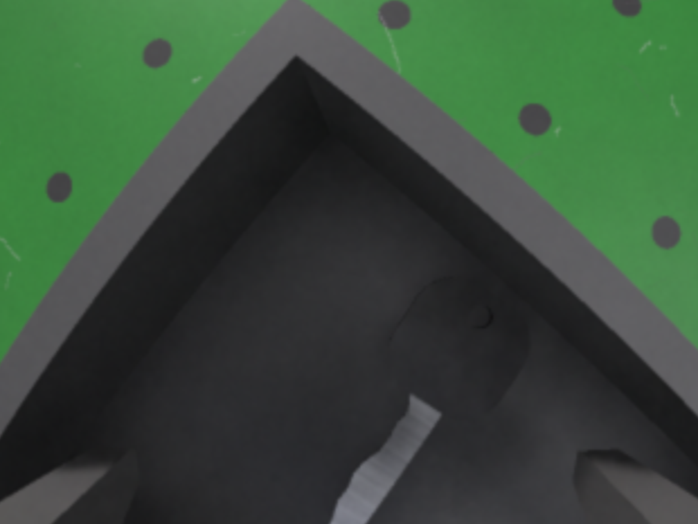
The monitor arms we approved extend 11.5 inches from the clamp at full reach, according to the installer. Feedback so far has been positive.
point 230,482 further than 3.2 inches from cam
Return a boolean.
true

